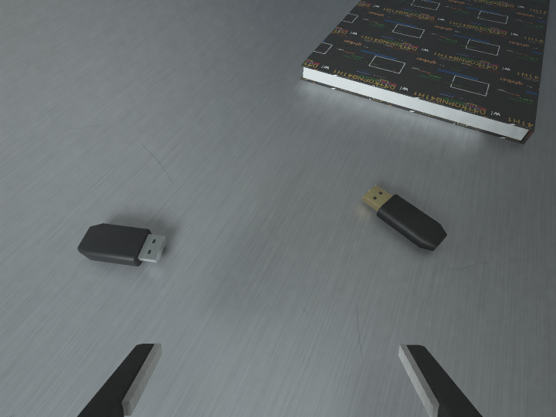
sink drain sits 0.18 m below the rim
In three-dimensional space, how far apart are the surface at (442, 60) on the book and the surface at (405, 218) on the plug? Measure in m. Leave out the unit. 0.16
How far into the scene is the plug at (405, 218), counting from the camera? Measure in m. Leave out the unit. 0.173
